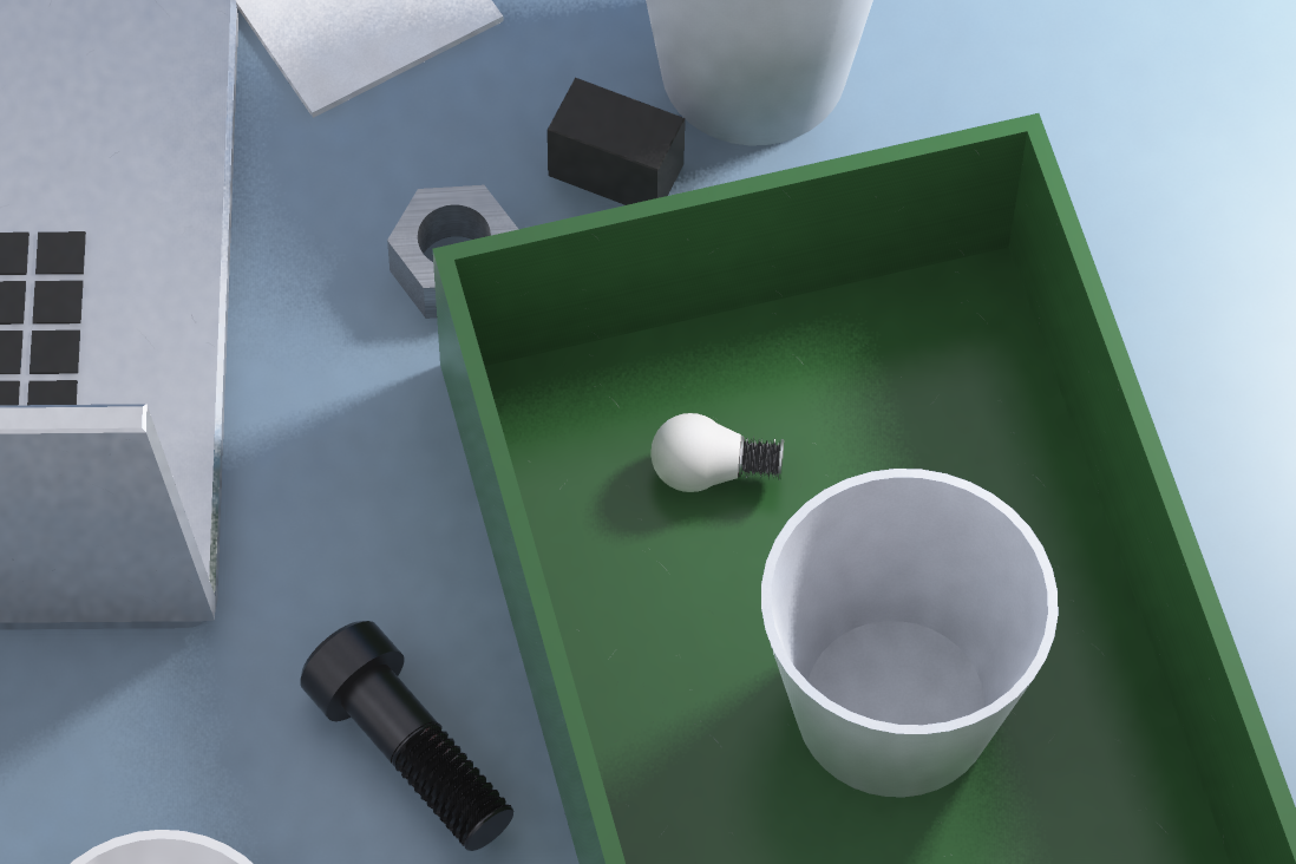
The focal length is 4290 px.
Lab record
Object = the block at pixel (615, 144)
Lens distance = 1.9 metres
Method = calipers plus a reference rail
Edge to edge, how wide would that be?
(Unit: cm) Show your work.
Distance from the camera ~ 190.0 cm, as given
Edges: (551, 122), (679, 170)
Apparent span = sqrt((679 - 551)**2 + (170 - 122)**2) = 137 px
Physical span = distance from the camera * apparent span / focal length = 190.0 * 137 / 4290 = 6.1 cm
